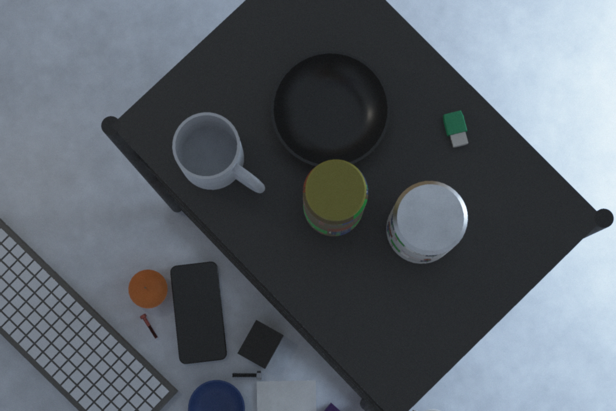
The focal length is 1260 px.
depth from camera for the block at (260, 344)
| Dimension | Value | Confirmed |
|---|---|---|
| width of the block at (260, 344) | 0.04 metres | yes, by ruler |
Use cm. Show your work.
Physical span ≈ 4.0 cm (given)
Edge pixels: (247, 336), (274, 352)
Span in pixels = sqrt((274 - 247)^2 + (352 - 336)^2) = 31 px
Distance from the camera = focal length * physical span / span in pixels = 1260 * 4.0 / 31 = 162.6 cm
